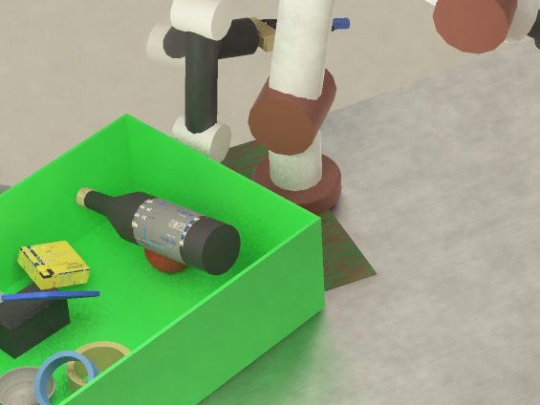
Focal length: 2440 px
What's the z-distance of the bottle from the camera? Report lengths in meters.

3.49 m

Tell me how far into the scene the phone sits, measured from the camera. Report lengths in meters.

3.39 m

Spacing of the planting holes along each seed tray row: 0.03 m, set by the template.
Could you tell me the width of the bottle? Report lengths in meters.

0.07 m

